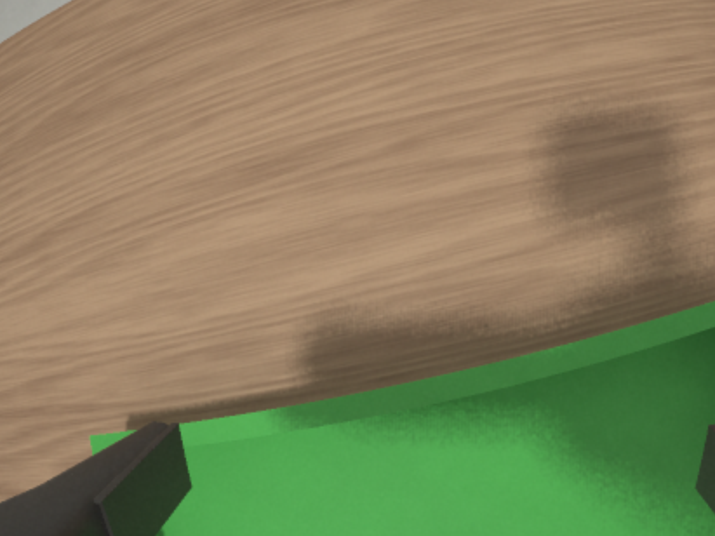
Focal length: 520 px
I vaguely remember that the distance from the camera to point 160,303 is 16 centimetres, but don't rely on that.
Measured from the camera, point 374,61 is 20 centimetres away.
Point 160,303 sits 20 centimetres from the camera.
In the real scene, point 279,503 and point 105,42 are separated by 24 centimetres, point to point.
